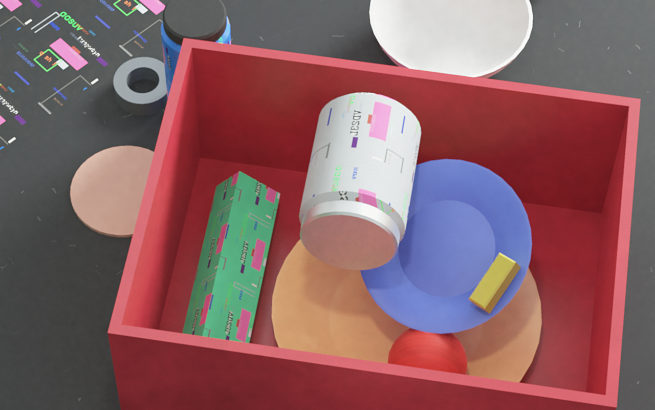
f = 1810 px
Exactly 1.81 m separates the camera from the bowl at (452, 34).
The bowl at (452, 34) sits 1.81 m from the camera.
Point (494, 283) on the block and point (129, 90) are 0.44 m apart.
